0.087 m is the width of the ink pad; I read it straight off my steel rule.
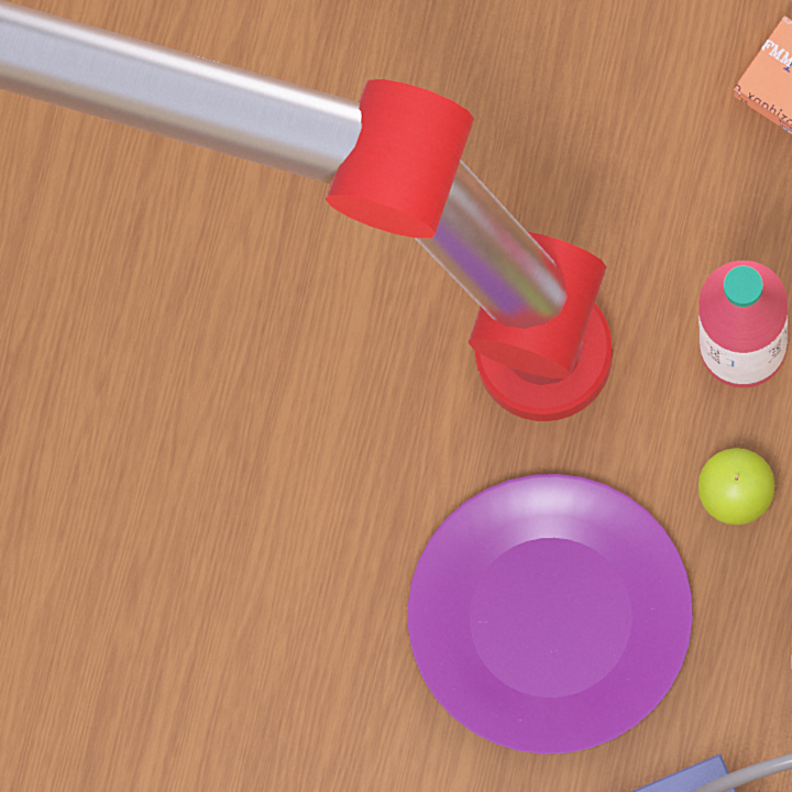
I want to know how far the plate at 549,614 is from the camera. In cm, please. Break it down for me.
Actual size ≈ 22.4 cm
Edges: (408, 613), (691, 613)
Size in pixels = 691 - 408 = 283 px
Focal length ≈ 6250 px
Distance = focal length * actual size / size in pixels = 6250 * 22.4 / 283 = 494.7 cm
